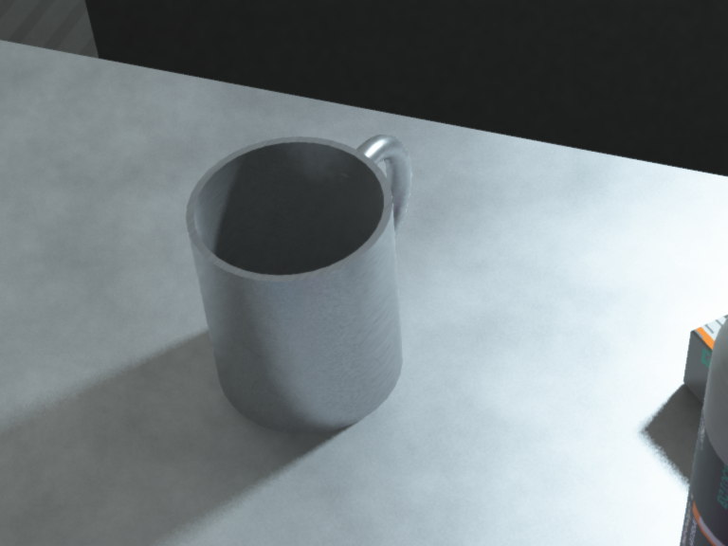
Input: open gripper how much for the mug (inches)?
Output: 2.9
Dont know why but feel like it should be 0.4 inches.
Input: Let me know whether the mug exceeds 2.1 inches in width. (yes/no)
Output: Yes.
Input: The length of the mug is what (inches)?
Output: 4.4
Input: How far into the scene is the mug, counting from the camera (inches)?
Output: 20.8
